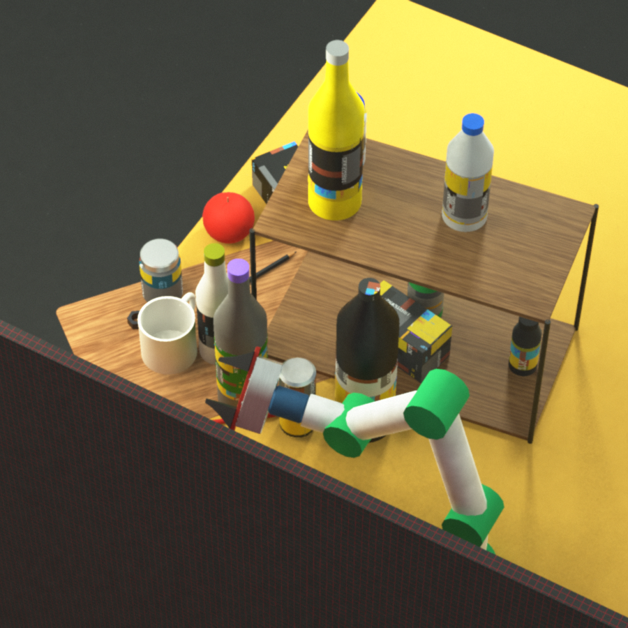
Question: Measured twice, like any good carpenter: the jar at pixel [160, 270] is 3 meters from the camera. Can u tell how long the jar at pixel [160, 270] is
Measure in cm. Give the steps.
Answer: Depth = 300.0 cm (as stated)
Endpoints: (157, 239), (163, 295)
Span in pixels = sqrt((163 - 157)^2 + (295 - 239)^2) = 56 px
Focal length: about 2090 px
Actual span = depth * span in pixels / focal length = 300.0 * 56 / 2090 = 8.0 cm
